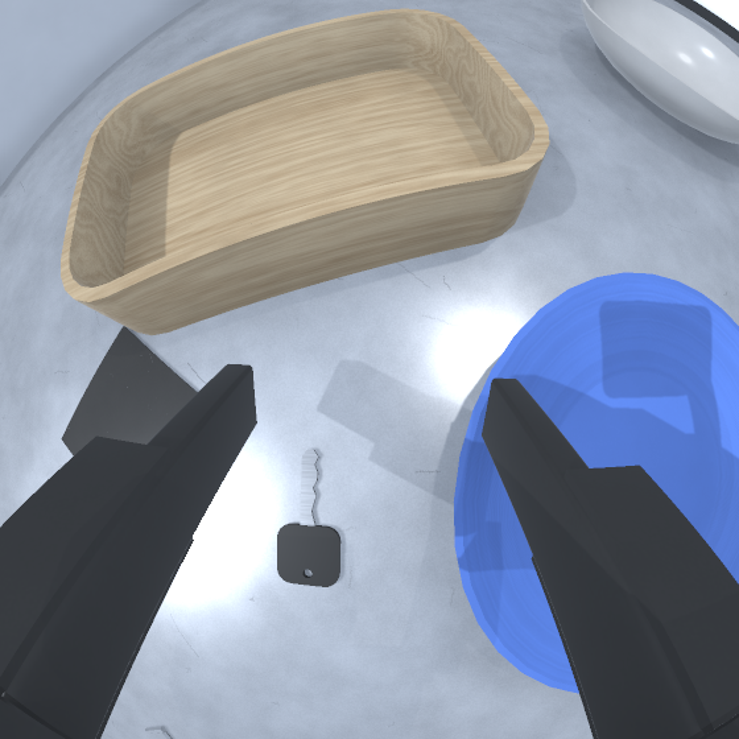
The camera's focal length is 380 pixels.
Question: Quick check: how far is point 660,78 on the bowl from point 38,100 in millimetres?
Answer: 555

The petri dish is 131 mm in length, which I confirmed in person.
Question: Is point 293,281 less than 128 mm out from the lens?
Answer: Nope

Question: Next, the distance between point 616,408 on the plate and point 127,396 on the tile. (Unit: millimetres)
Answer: 232

